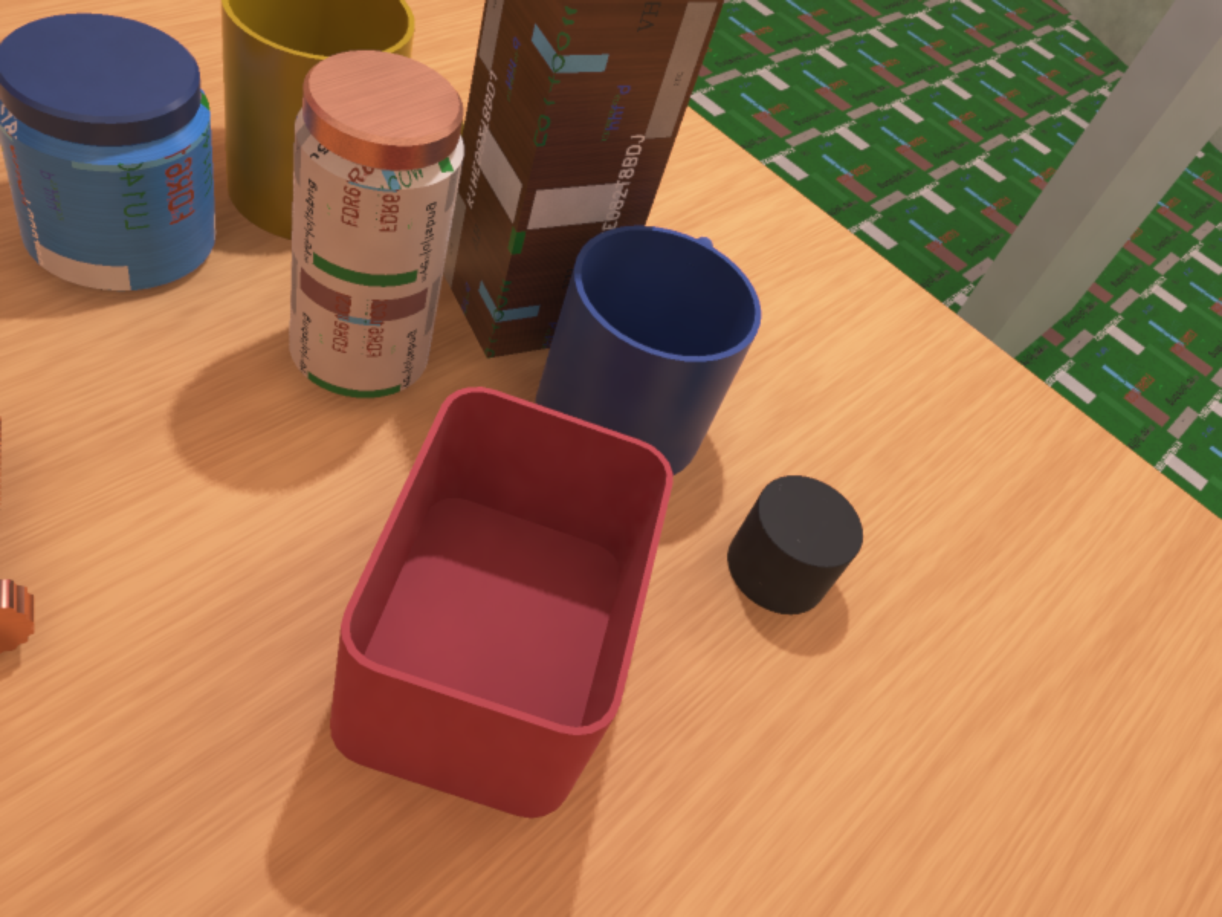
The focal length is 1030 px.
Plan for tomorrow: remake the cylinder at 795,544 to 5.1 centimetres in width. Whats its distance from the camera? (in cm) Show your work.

Actual span ≈ 4.8 cm
Opposite edges: (749, 512), (837, 578)
Span in the image = √((837 − 749)² + (578 − 512)²) = 110 px
Depth = focal length × actual span ÷ span in the image = 1030 × 4.8 ÷ 110 = 44.9 cm
